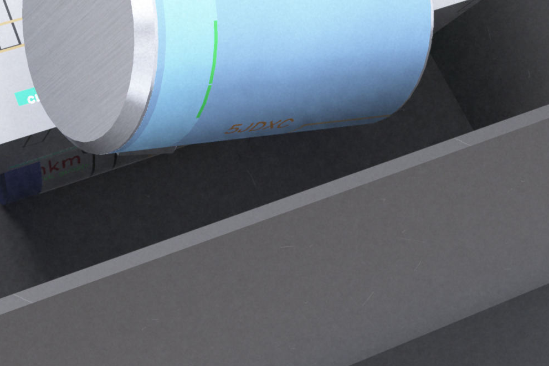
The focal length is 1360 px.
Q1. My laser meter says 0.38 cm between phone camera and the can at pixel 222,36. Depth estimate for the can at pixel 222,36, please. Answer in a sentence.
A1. That 0.38 cm doesn't fit this picture. I'd estimate 0.38 meters.

